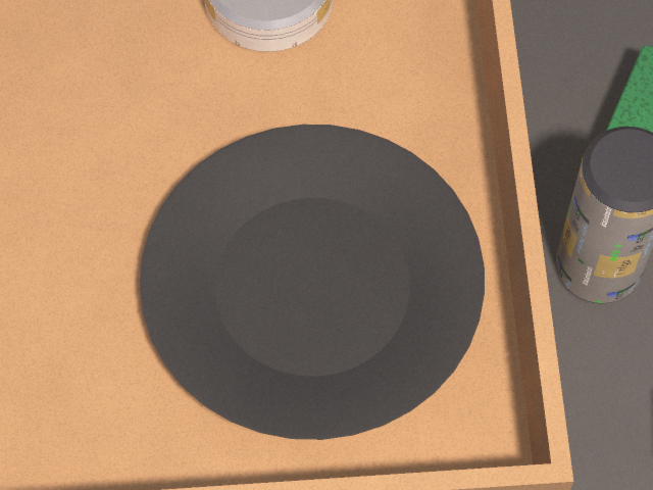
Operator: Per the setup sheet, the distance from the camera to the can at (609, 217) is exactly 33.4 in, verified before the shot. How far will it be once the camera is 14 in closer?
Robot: 19.4 in
